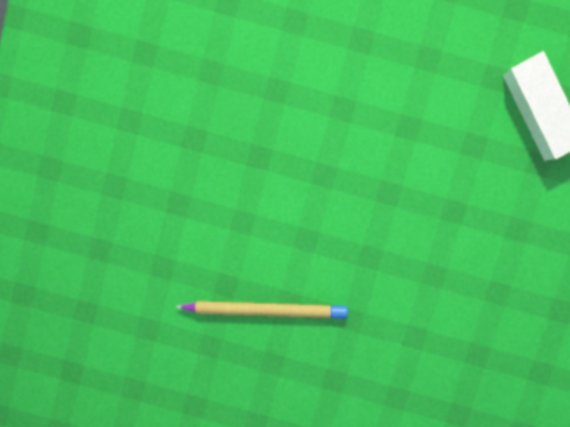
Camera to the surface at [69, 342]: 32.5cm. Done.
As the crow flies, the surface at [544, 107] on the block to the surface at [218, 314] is 20.4cm.
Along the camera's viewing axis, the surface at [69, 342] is 32.5cm out.
